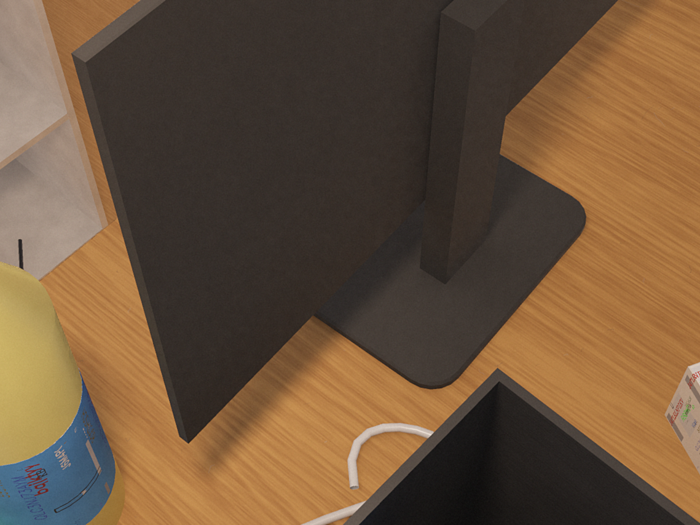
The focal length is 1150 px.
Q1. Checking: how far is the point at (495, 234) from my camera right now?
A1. 92.5 centimetres.

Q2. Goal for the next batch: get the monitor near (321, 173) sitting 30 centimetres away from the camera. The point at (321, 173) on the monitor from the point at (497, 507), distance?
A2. 23.7 centimetres.

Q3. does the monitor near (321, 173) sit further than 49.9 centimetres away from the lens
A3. Yes.

